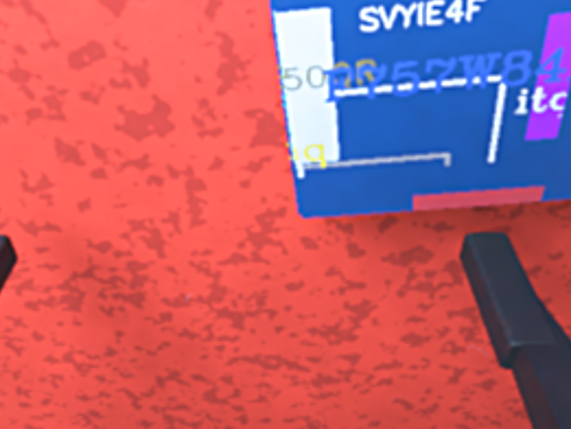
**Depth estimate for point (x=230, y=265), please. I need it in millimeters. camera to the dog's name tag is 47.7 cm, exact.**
153

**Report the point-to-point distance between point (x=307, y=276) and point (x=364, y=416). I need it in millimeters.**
88

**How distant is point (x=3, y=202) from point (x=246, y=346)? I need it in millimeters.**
90

